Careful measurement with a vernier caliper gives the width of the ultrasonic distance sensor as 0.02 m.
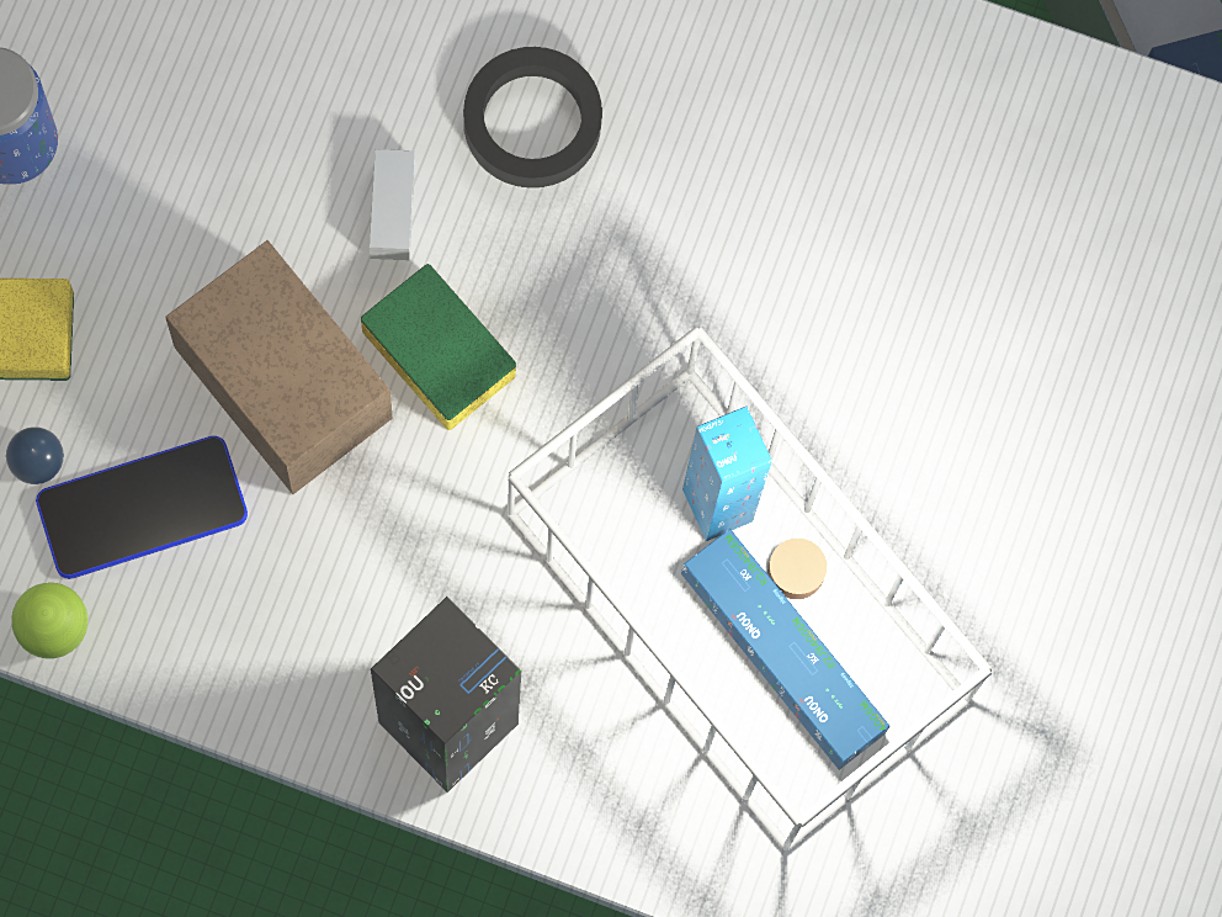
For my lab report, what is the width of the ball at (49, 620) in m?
0.05 m, roughly.
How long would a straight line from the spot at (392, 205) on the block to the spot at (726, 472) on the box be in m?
approx 0.38 m
